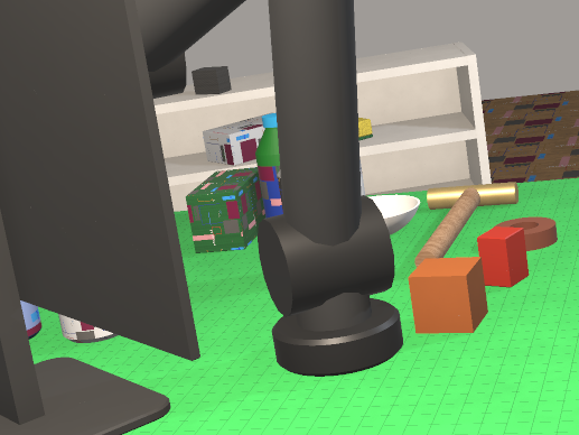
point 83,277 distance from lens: 102.6 centimeters
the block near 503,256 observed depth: 132.7 centimeters
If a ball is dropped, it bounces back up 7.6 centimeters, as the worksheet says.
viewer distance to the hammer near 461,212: 155.7 centimeters
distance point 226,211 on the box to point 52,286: 56.2 centimeters
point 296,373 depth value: 119.3 centimeters
